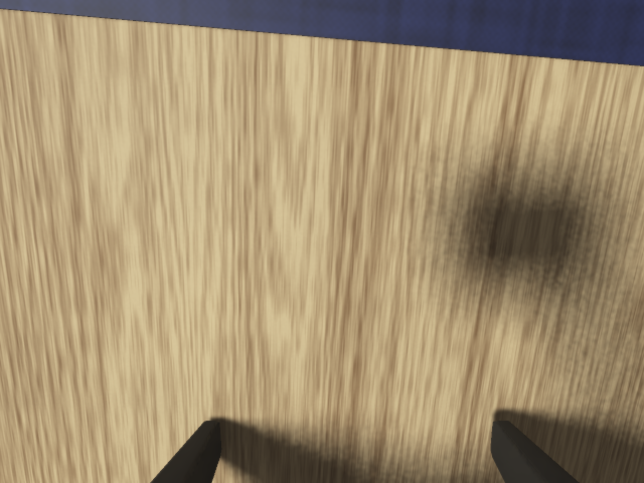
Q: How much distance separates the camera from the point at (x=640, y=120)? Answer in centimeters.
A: 10.1 cm
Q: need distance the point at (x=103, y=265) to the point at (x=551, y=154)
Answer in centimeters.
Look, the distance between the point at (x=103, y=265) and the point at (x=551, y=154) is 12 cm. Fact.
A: 12 cm
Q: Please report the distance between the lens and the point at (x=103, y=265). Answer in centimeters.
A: 10.1 cm
